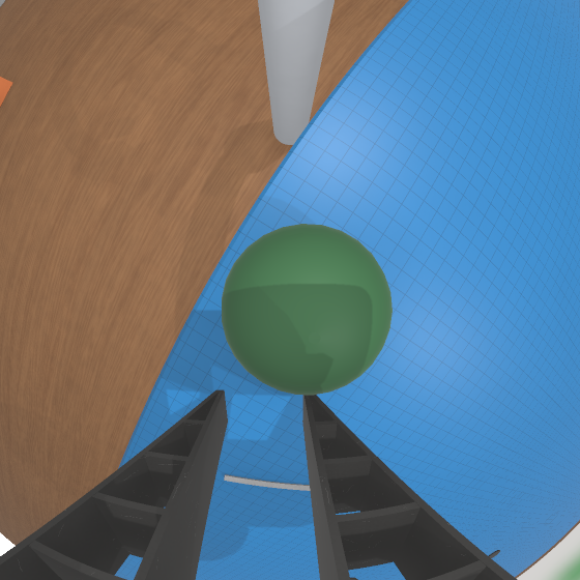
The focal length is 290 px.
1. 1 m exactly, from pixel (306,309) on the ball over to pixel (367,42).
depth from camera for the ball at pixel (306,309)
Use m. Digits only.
0.07
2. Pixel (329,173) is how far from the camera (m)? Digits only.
0.12
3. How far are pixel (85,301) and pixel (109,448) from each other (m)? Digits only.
0.63
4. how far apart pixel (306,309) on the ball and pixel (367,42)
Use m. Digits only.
1
